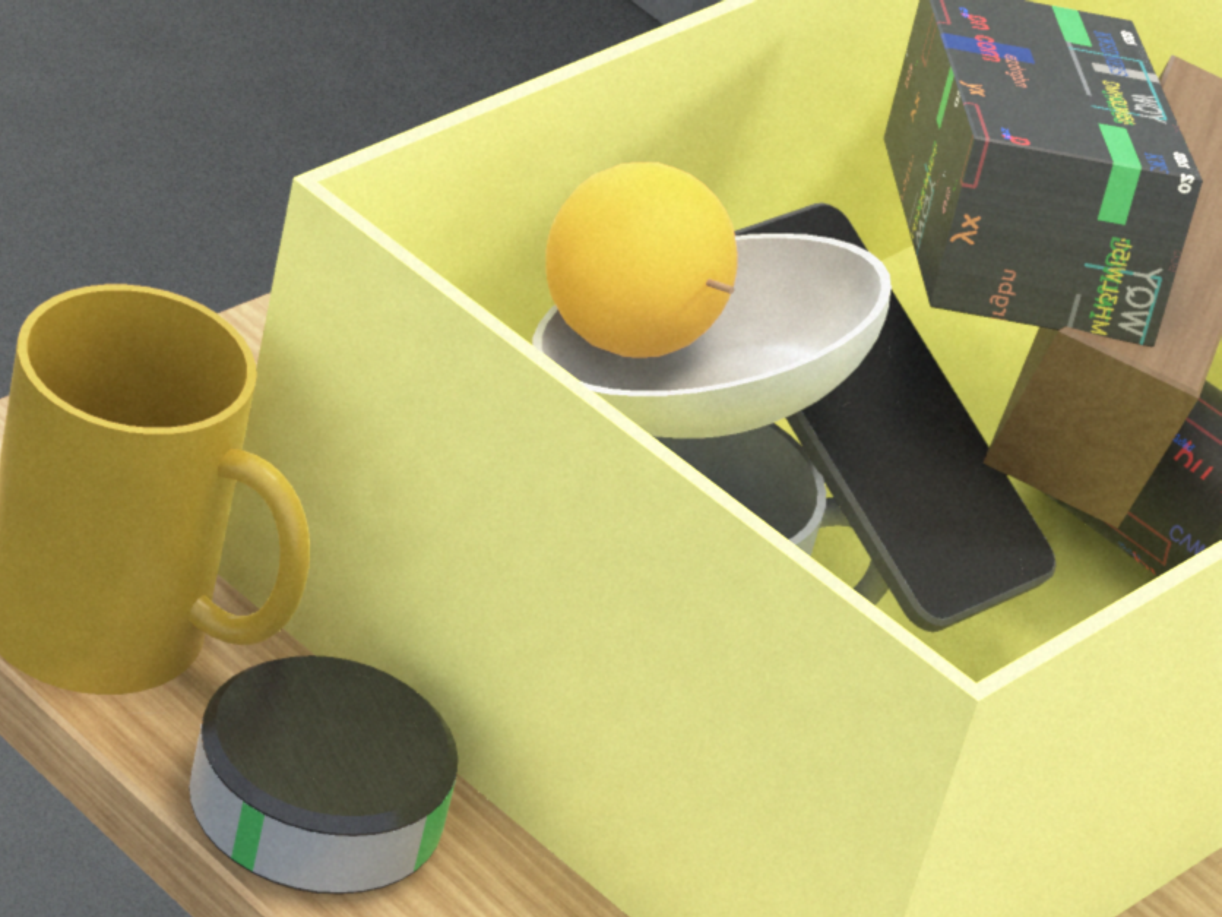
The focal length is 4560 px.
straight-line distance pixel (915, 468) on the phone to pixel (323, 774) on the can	25 centimeters
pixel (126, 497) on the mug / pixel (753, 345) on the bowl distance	22 centimeters
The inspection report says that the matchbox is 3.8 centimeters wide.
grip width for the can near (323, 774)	8 centimeters
